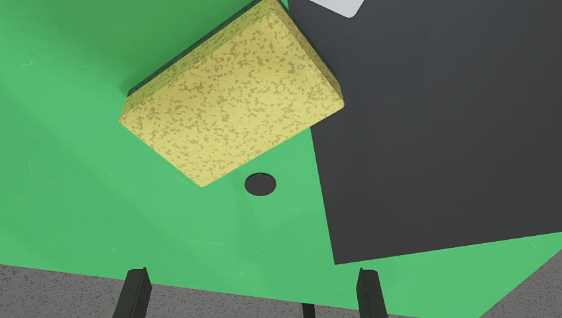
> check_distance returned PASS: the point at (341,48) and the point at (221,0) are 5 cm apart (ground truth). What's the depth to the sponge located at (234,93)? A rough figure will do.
17 cm.
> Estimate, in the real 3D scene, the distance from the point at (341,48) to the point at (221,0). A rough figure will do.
5 cm.
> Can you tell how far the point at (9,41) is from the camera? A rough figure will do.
17 cm.
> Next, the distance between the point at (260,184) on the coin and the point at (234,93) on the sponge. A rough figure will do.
7 cm.
